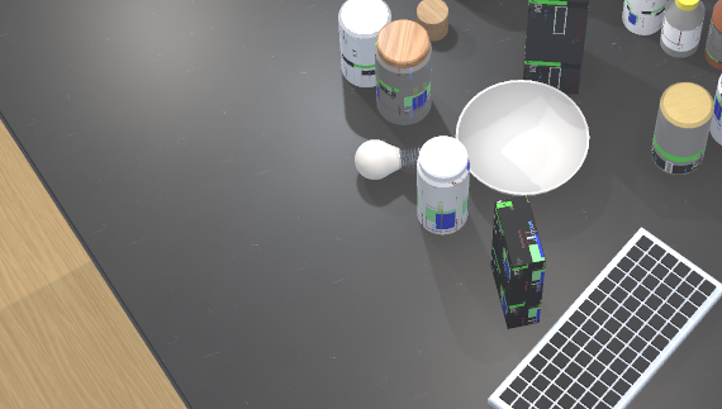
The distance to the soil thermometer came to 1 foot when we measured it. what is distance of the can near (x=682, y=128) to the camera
approx. 8 feet
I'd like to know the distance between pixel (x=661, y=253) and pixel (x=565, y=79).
approx. 1 foot
